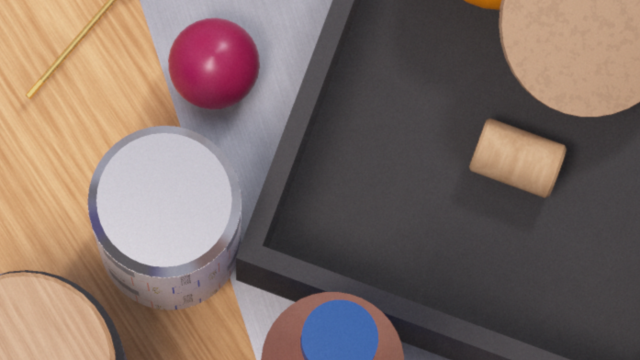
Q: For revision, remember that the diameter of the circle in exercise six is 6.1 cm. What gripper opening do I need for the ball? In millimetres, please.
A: 42 millimeters
